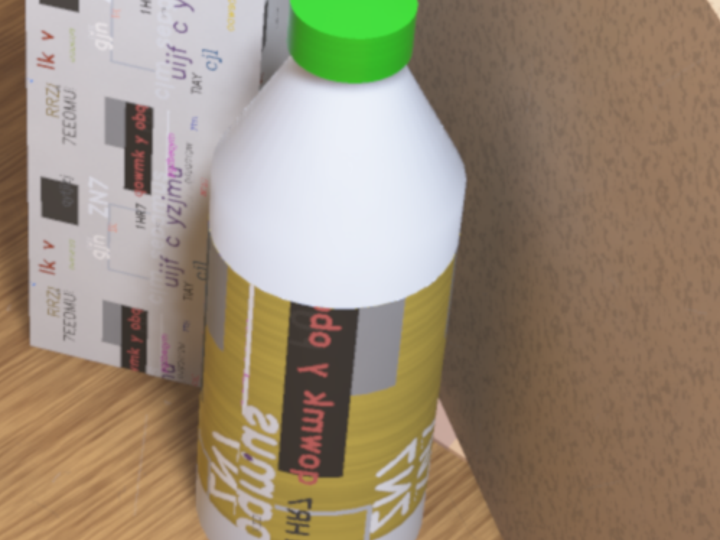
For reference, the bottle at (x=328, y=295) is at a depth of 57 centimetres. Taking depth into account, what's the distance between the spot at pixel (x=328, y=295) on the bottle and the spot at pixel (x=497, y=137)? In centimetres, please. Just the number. 6.4
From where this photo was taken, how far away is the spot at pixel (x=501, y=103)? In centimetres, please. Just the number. 60.2
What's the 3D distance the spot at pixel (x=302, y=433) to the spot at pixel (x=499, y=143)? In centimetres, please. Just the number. 7.9
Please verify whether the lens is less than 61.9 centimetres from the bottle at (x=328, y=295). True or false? true
